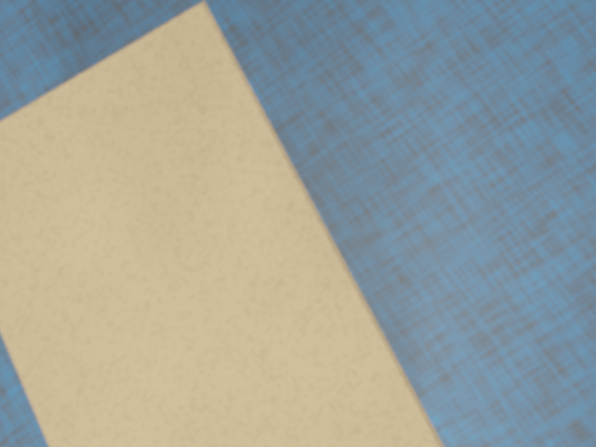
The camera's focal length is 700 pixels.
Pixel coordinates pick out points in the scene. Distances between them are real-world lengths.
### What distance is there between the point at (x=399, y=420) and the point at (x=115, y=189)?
7.2 cm

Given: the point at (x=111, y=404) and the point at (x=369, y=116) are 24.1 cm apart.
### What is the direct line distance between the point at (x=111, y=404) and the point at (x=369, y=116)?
24.1 cm

